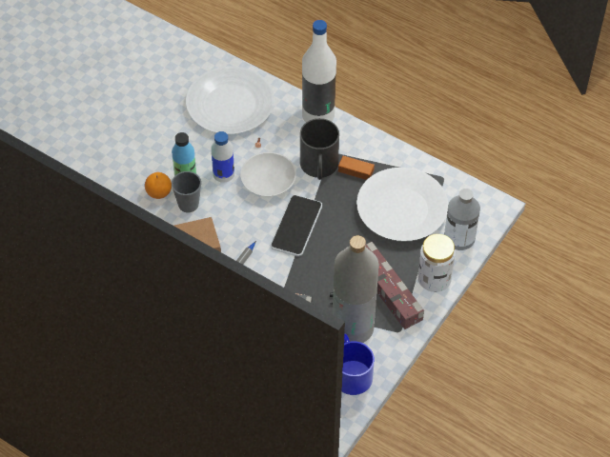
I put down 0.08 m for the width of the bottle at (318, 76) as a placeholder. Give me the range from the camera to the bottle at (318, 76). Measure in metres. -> ~3.3 m
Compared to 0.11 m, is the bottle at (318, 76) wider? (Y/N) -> N
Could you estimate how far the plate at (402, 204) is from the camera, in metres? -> ~3.31 m
